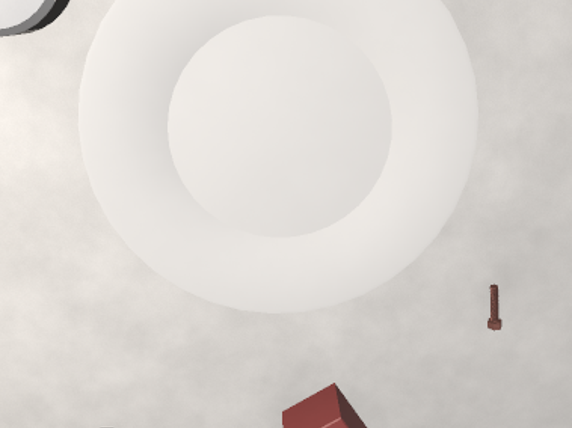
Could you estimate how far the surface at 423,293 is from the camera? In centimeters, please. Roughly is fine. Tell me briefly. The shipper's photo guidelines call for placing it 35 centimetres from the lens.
Approximately 45 centimetres.
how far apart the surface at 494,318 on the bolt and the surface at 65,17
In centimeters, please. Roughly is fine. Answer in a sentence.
I get 36 centimetres.
